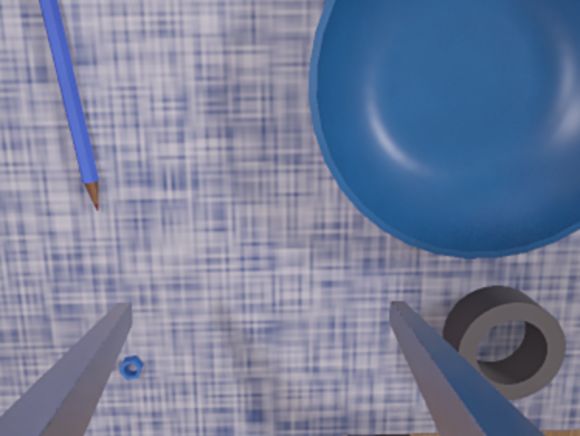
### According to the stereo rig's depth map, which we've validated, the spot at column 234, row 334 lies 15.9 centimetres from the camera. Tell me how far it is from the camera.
15.9 centimetres

